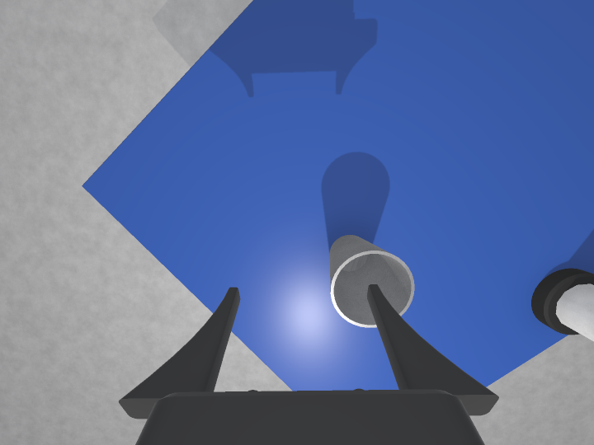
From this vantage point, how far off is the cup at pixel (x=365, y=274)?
~29.8 centimetres
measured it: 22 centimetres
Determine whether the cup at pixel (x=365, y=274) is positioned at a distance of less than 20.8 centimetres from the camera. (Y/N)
N
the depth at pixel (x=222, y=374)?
~93.5 centimetres
